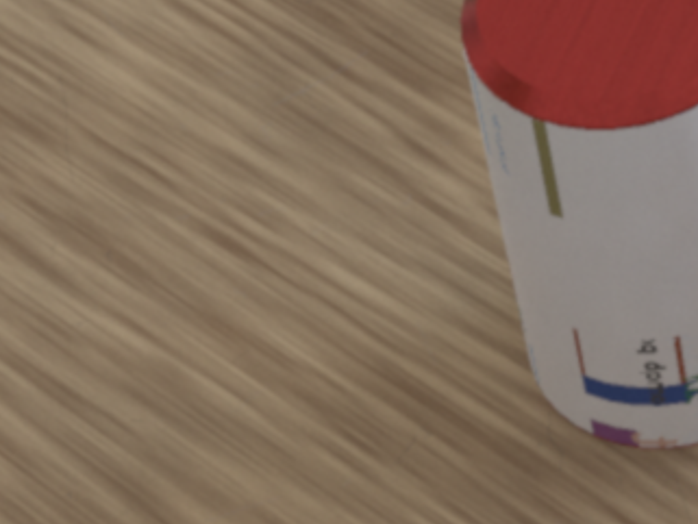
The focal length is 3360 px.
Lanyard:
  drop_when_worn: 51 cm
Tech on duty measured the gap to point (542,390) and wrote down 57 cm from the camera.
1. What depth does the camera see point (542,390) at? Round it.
57 cm.
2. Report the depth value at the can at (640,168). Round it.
50 cm.
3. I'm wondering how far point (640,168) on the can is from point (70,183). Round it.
15 cm.
